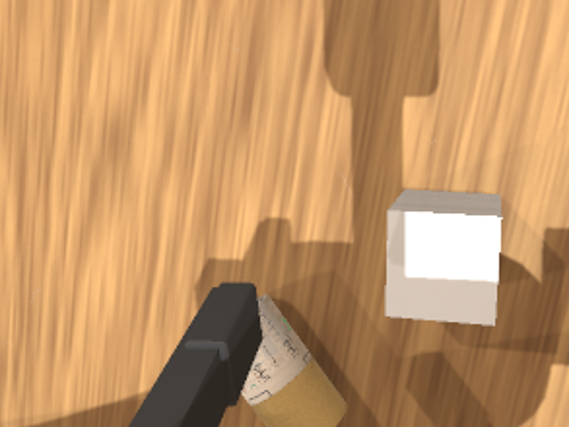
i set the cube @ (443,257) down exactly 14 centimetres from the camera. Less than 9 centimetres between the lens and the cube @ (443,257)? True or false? False
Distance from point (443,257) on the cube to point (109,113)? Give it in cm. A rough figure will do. 12 centimetres
